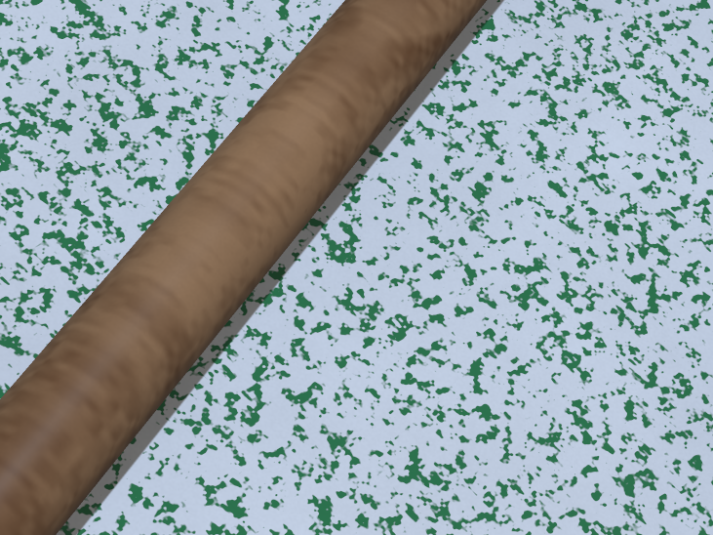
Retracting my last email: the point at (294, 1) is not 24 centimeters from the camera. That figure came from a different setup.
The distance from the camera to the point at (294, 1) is 53.6 centimeters.
